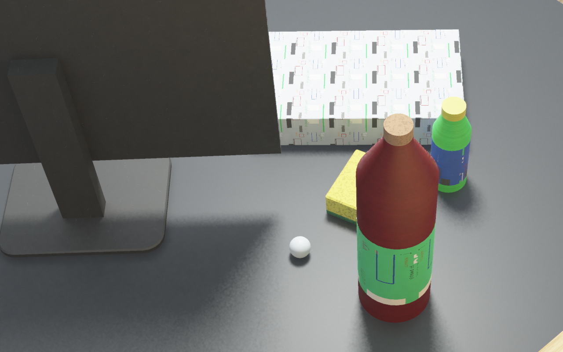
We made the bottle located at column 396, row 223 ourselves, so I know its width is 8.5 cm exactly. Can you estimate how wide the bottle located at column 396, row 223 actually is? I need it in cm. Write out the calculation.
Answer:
Actual span ~ 8.5 cm (as stated)
No estimate is needed, so the answer is 8.5 cm.
